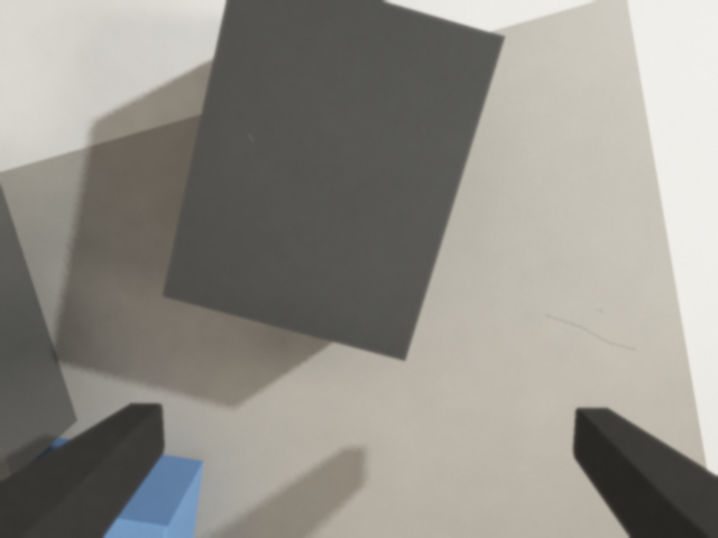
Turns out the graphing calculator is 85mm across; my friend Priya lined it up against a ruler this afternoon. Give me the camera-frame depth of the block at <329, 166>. Approx. 113mm
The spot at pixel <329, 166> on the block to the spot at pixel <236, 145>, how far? Approx. 19mm
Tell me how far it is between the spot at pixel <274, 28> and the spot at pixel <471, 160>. Approx. 75mm
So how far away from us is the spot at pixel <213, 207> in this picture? Approx. 115mm
